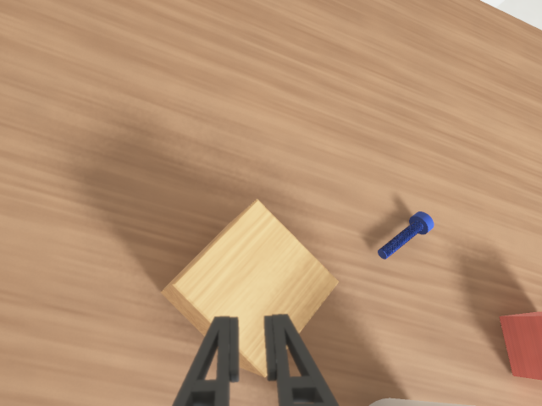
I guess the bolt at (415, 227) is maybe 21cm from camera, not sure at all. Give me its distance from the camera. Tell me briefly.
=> Its depth is about 28.2cm.
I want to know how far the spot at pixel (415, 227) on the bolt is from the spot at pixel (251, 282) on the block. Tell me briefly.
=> Roughly 14.6cm.
